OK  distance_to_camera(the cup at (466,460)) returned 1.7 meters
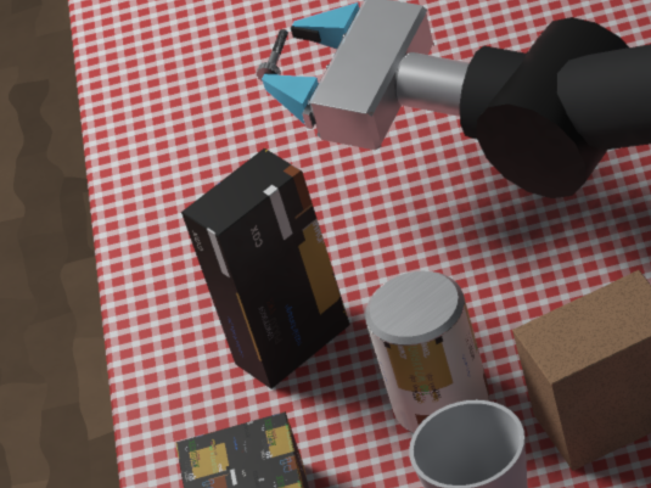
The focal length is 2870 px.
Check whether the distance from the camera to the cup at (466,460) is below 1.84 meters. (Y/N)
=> Y
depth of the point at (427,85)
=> 1.83 meters from the camera.
